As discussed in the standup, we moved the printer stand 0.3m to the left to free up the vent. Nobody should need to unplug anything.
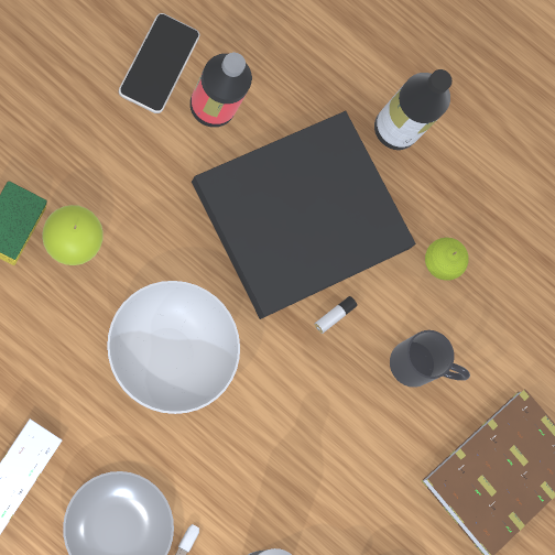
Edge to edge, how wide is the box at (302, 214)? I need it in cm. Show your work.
Depth ≈ 194.0 cm
Edge pixels: (225, 248), (379, 175)
Apparent span = √((379 − 225)² + (248 − 175)²) = 170 px
Focal length ≈ 1370 px
Physical span = depth × apparent span ÷ focal length = 194.0 × 170 ÷ 1370 = 24.1 cm
